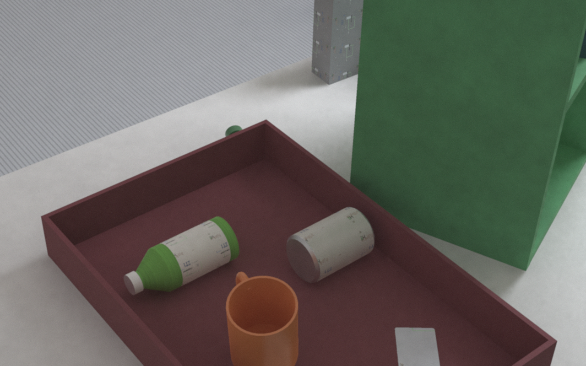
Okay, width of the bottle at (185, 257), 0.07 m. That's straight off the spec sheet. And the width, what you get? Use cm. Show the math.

Real size = 7.0 cm (from the question)
So the width is 7.0 cm.
